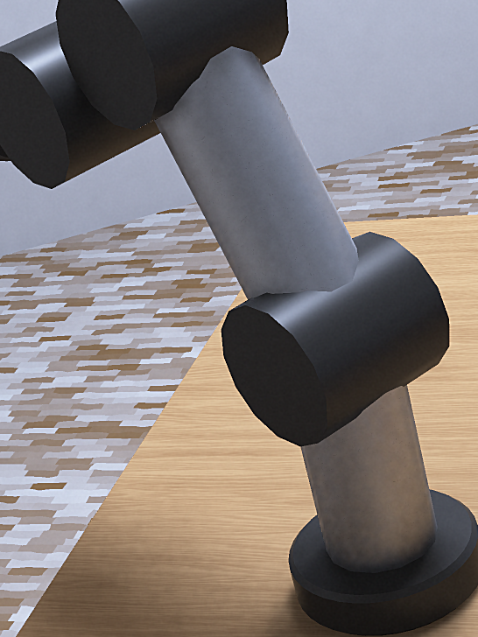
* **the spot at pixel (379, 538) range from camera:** 1.27 metres
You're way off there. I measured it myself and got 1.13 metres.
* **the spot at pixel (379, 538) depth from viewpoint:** 1.13 metres
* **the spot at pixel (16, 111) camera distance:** 1.14 metres
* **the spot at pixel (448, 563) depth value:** 1.13 metres
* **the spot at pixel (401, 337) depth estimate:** 1.08 metres
